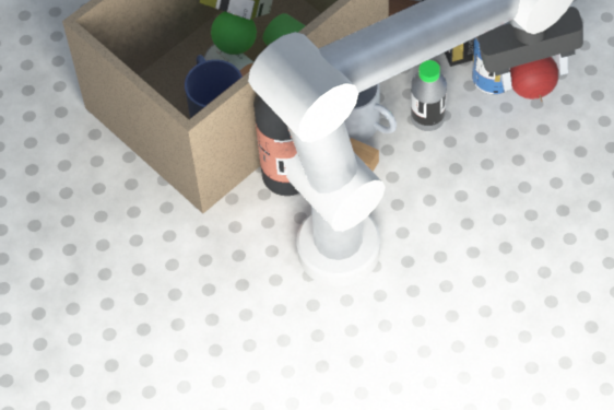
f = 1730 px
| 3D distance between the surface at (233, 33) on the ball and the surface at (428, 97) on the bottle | 0.3 metres |
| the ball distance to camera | 2.52 metres |
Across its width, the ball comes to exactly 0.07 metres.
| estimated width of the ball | 0.07 metres |
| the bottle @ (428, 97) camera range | 2.74 metres |
